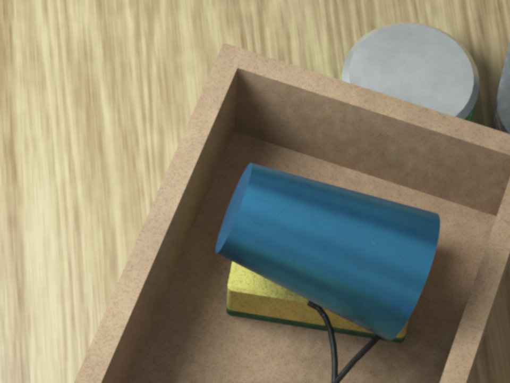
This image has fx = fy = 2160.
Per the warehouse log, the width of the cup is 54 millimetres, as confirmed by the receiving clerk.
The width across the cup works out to 54 millimetres.
